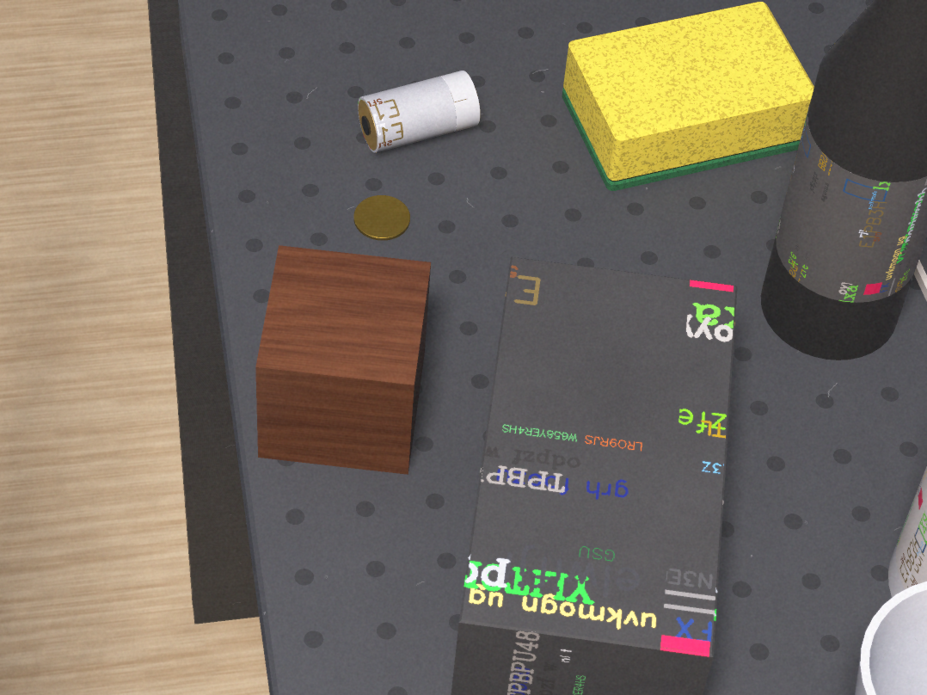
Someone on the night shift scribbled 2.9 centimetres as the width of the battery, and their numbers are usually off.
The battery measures 2.6 centimetres across.
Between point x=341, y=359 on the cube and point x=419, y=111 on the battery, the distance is 17.7 centimetres.
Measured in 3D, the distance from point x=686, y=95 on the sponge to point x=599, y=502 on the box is 24.6 centimetres.
